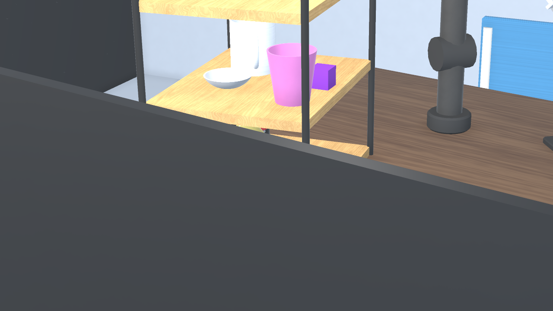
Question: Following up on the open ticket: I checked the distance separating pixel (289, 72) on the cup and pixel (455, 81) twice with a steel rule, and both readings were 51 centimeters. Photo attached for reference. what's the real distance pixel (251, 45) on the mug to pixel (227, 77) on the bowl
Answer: about 6.8 centimeters

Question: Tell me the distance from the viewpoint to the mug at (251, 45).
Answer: about 172.2 centimeters

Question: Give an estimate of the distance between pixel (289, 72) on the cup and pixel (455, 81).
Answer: 51 centimeters

